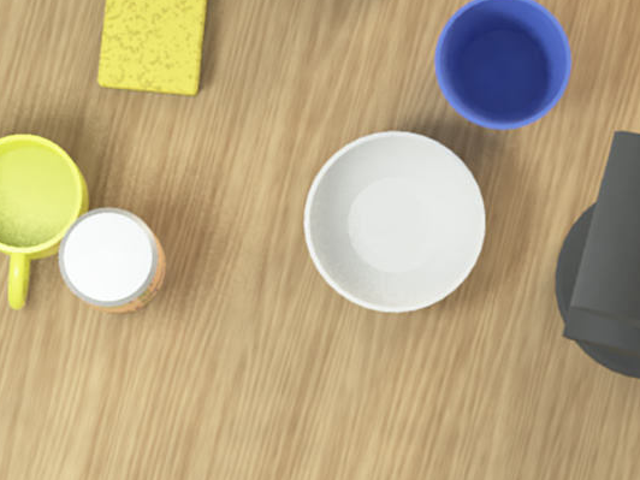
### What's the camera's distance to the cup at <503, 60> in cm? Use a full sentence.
The cup at <503, 60> sits 500 cm from the camera.

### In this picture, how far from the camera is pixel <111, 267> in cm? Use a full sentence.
Pixel <111, 267> has a depth from the camera of 489 cm.

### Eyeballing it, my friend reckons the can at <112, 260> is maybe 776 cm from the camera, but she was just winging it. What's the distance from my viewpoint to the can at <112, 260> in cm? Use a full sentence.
Relative to the camera, the can at <112, 260> sits at a depth of 489 cm.

